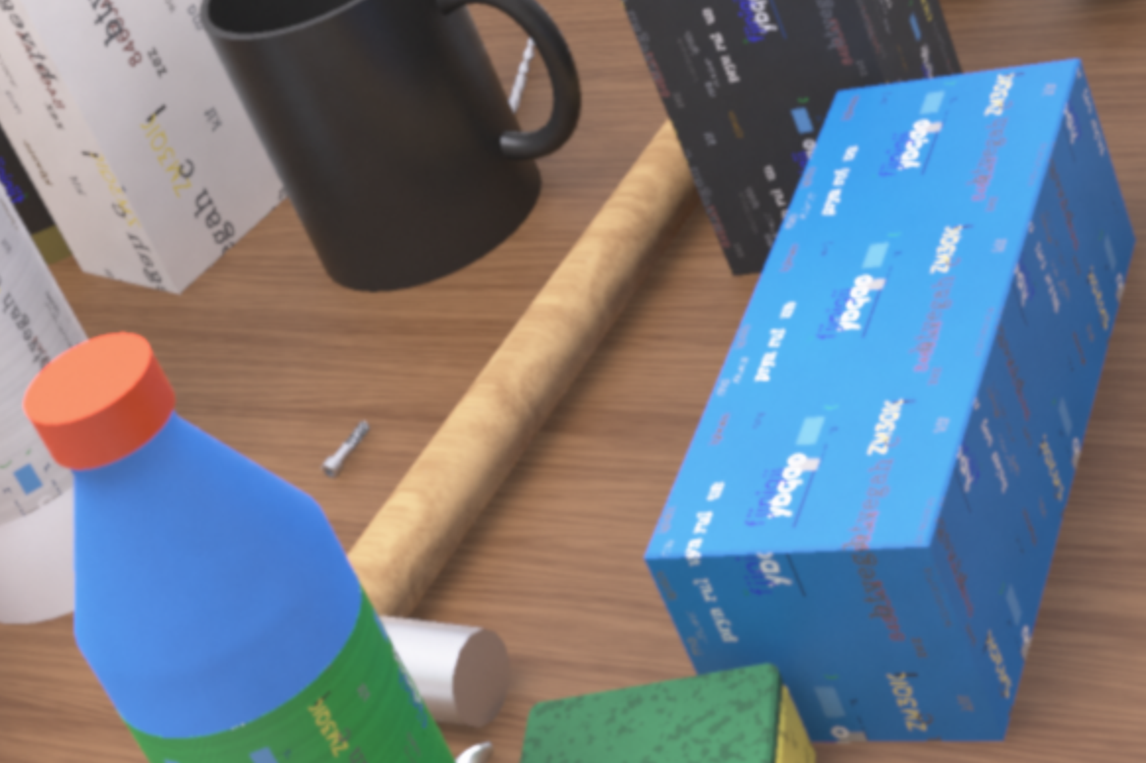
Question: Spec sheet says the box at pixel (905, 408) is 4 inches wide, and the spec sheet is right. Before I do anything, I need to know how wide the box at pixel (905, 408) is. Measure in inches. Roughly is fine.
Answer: 4 inches

